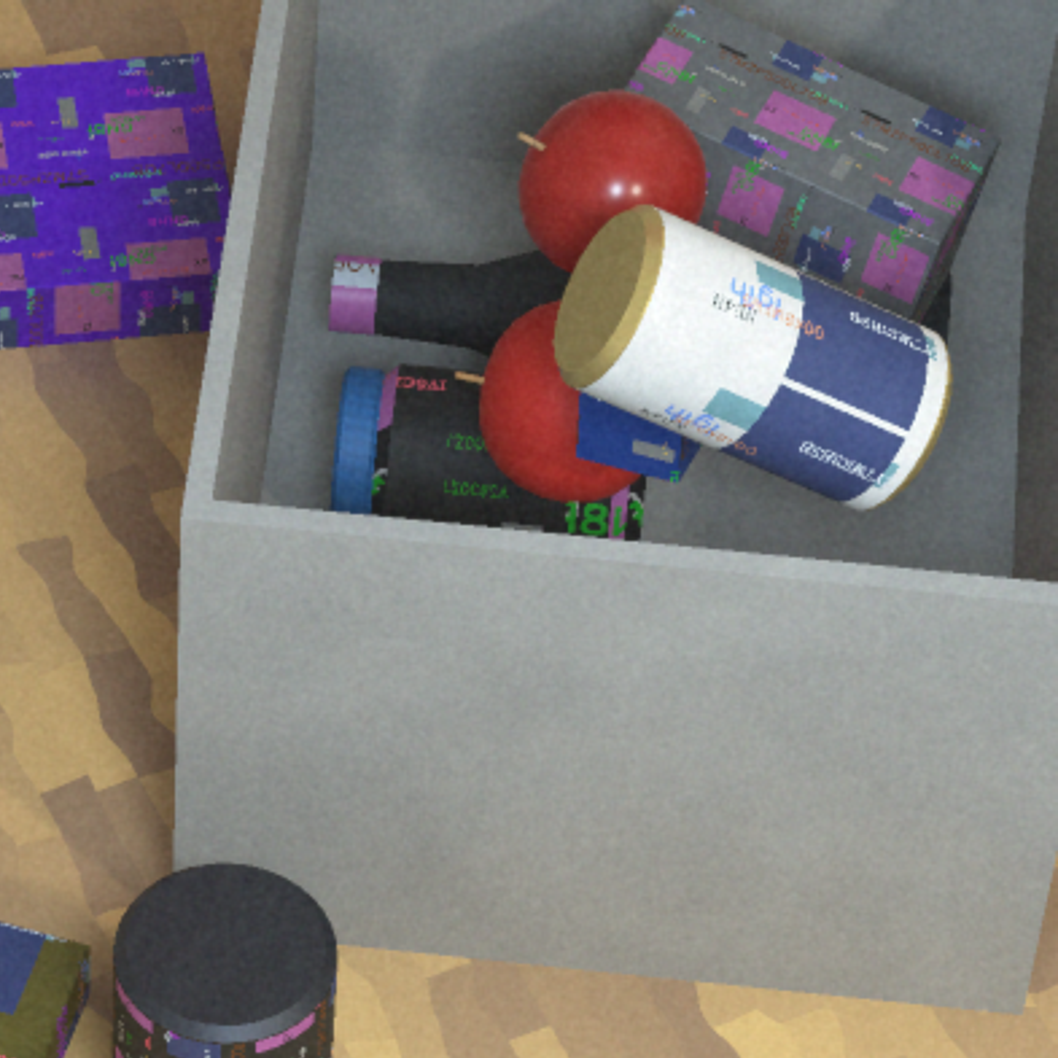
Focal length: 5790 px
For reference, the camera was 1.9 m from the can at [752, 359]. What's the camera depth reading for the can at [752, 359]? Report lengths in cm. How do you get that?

Depth = 190.0 cm (given)
No estimate is needed, so the answer is 190.0 cm.
